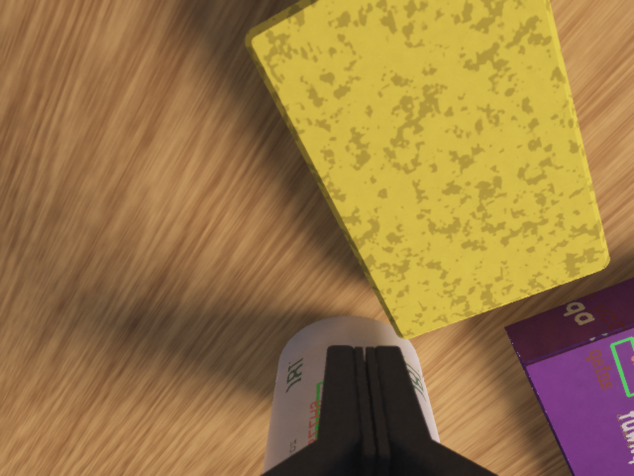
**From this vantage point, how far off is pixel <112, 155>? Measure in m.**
approximately 0.149 metres

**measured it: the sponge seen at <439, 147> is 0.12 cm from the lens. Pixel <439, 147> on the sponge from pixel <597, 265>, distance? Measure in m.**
approximately 0.063 metres

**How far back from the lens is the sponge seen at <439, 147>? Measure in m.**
About 0.117 metres, going by the photo. Is 0.12 cm a typo?

